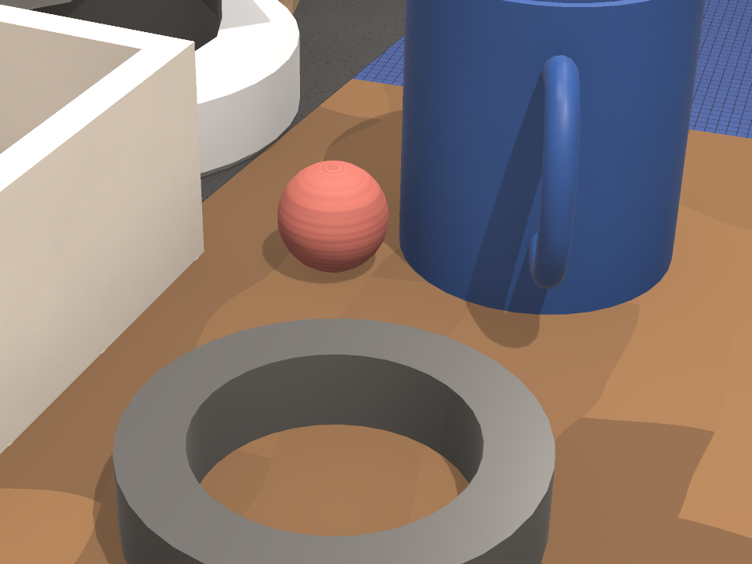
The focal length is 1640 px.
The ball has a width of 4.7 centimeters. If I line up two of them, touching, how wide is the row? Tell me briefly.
Going by the figure you gave, it's 9.4 centimeters.

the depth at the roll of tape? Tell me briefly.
The camera is separated from the roll of tape by 60.9 centimeters.

